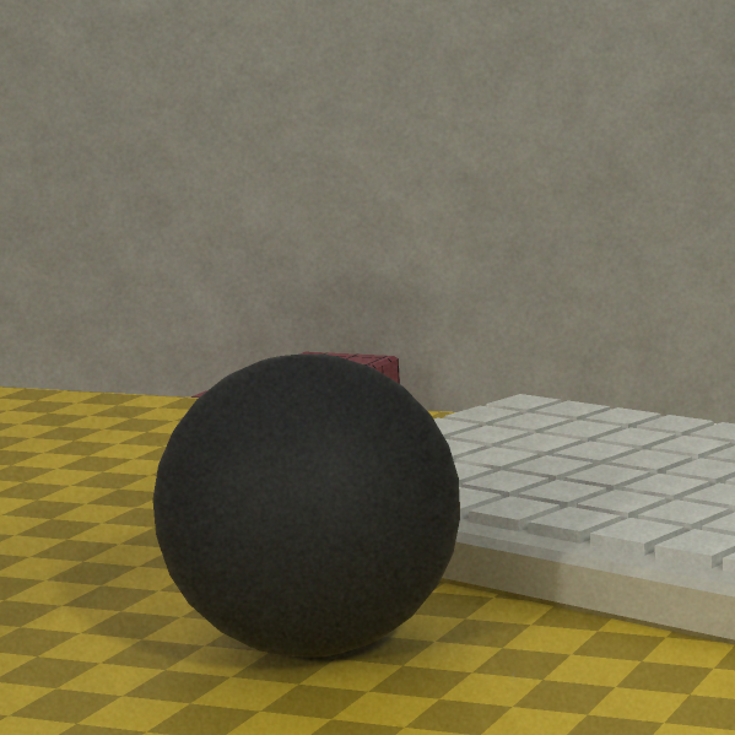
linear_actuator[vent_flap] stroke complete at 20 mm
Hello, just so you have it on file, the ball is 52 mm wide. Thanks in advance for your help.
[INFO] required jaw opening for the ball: 52 mm
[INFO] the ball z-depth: 339 mm
